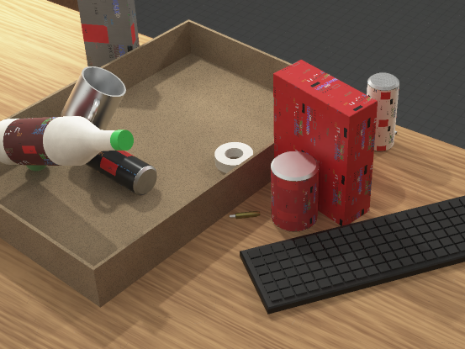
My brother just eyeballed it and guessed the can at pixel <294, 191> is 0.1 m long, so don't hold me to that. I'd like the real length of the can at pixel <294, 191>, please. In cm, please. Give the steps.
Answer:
Distance from the camera ≈ 144.6 cm
Endpoints: (294, 151), (294, 231)
Size in pixels = 231 − 151 = 80 px
Focal length ≈ 930 px
Real size = distance from the camera × size in pixels ÷ focal length = 144.6 × 80 ÷ 930 = 12.4 cm
